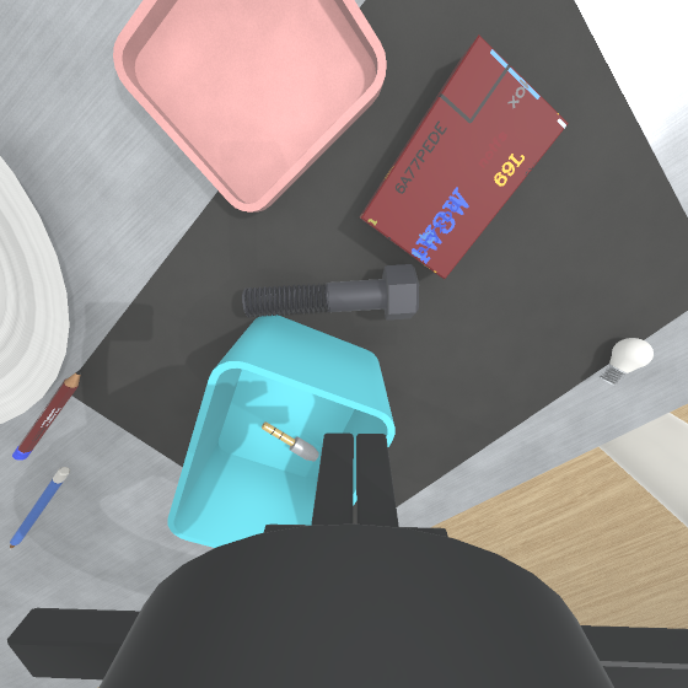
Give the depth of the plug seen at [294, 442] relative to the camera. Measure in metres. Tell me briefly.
About 0.255m from the camera.
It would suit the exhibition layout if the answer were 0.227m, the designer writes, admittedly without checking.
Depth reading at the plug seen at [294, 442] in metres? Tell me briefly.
0.255m from the camera.
